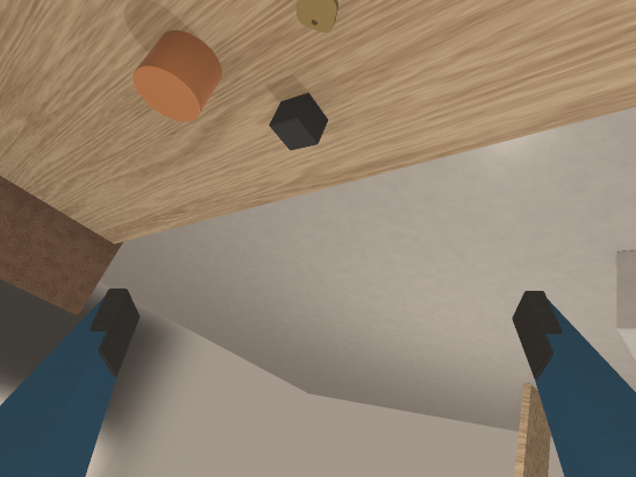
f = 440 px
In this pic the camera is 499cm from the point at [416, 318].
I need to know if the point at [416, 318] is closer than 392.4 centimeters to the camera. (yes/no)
no

